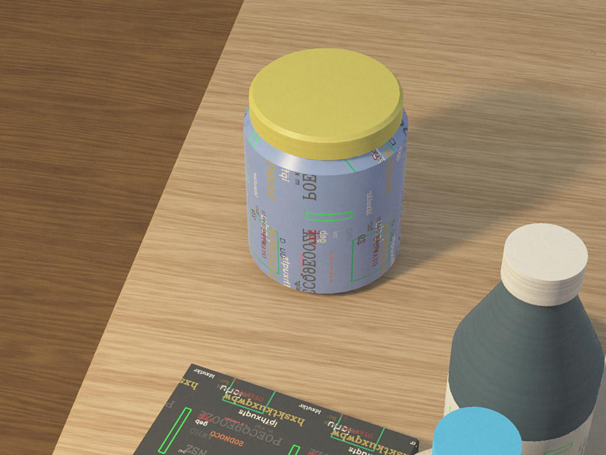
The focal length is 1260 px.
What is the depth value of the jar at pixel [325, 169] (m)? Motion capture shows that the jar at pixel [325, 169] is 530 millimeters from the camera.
0.53 meters

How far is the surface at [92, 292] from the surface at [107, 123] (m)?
approximately 0.321 meters

